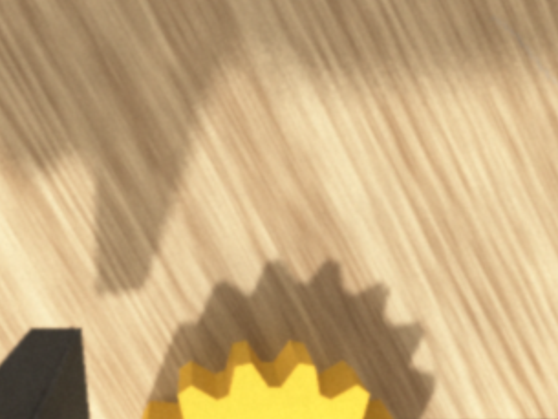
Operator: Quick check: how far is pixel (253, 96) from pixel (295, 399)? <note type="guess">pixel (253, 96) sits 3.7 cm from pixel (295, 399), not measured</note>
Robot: 4.3 cm or so.
